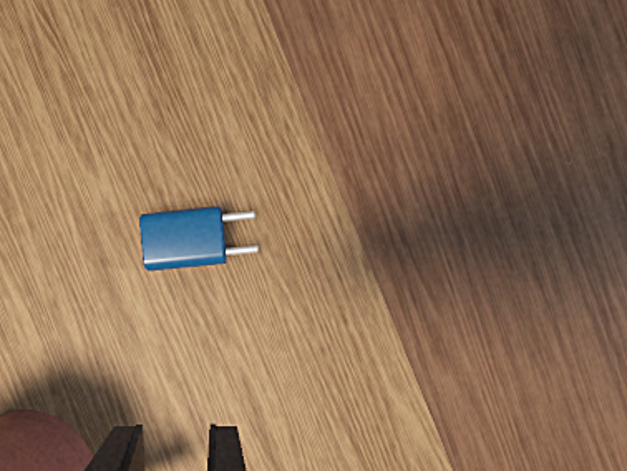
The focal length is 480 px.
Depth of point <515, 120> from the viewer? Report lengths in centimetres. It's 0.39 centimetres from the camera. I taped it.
About 29.5 centimetres, going by the photo. Is 0.39 centimetres a typo?
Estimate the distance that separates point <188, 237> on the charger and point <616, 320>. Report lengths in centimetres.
Roughly 23.9 centimetres
